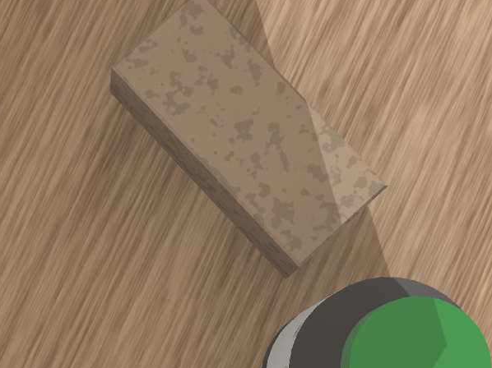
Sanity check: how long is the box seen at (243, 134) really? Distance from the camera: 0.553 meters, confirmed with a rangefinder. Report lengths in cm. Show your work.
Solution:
Distance from the camera = 55.3 cm (from the question)
Opposite edges: (149, 33), (337, 232)
Apparent size = sqrt((337 - 149)^2 + (232 - 33)^2) = 274 px
Focal length: about 1680 px
Actual size = distance from the camera * apparent size / focal length = 55.3 * 274 / 1680 = 9.0 cm
